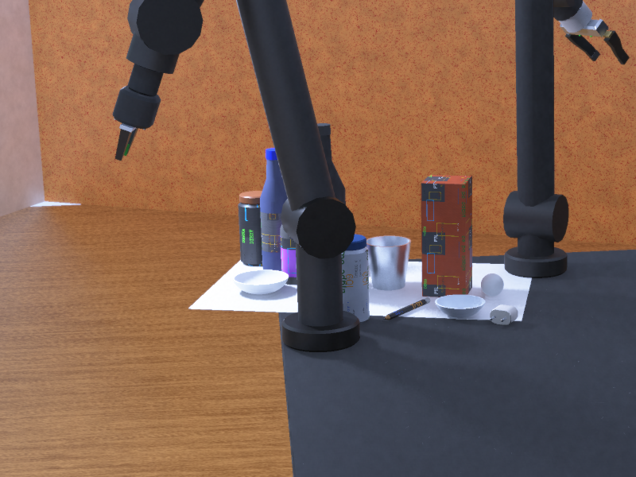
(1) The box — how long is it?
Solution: Around 0.7 feet long.
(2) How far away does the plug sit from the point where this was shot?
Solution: Maybe 6.9 feet.
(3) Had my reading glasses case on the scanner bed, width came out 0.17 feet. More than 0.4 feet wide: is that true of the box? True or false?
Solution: false
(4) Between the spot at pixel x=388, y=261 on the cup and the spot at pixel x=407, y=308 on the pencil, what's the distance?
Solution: It comes to 0.5 feet.
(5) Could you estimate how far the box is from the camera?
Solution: Depth: 7.4 feet.
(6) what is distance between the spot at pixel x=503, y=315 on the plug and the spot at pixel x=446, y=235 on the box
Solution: Around 0.7 feet, point to point.
